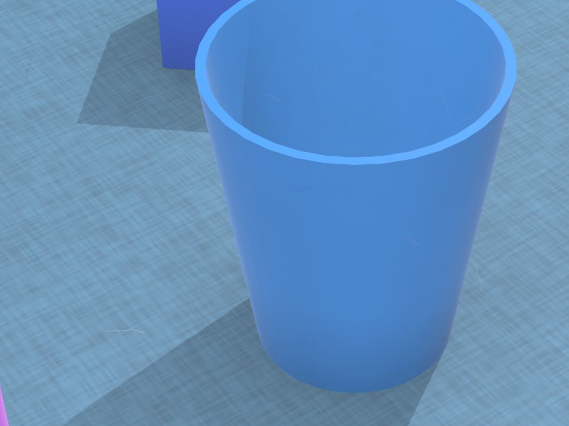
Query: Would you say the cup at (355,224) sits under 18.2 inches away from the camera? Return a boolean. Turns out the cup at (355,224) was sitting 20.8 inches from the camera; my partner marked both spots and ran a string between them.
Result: False.
